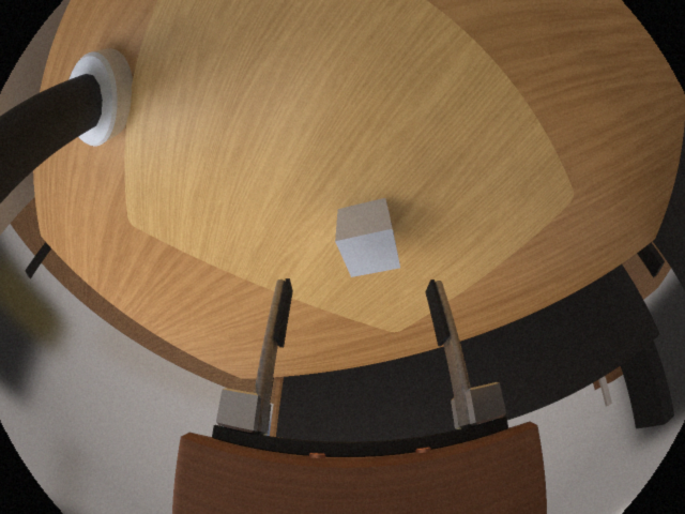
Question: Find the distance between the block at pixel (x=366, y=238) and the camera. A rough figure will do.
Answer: The depth is 16 cm.

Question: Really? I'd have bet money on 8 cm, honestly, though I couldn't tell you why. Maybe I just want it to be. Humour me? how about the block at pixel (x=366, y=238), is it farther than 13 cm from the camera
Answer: yes

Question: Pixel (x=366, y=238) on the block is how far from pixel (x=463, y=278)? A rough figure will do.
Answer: About 16 cm apart.

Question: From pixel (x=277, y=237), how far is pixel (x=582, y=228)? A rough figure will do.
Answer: 36 cm

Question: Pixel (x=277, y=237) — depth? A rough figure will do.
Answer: Its depth is about 21 cm.

